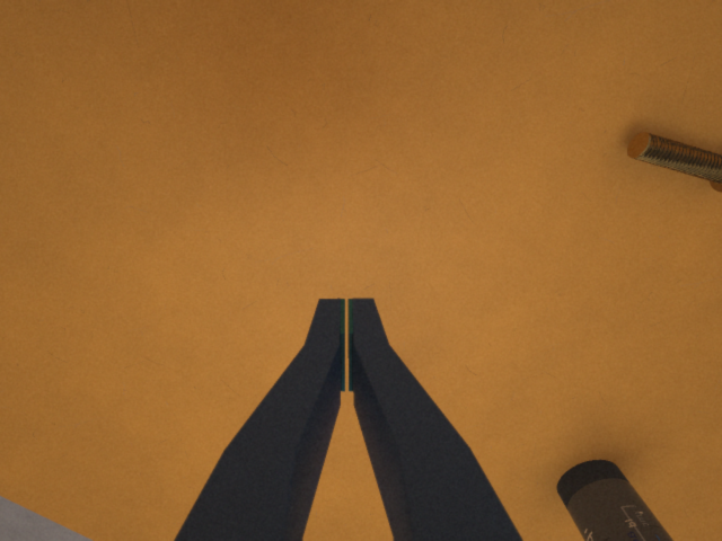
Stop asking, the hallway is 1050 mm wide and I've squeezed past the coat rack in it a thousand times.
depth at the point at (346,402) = 249 mm.
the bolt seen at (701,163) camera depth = 185 mm.
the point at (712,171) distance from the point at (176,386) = 293 mm.
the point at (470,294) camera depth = 222 mm.
